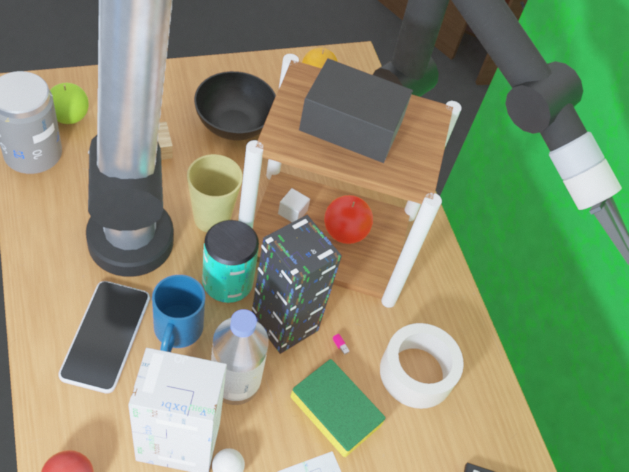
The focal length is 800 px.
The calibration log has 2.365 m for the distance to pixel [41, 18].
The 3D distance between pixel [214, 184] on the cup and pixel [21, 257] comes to 0.297 m.
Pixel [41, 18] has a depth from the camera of 2.365 m.
